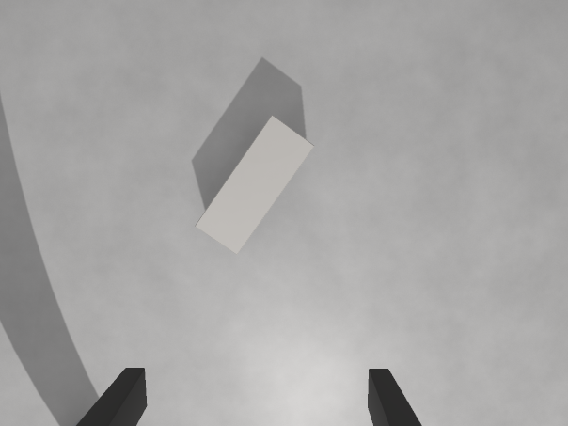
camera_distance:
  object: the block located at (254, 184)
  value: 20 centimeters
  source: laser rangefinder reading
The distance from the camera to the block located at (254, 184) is 20 centimeters.
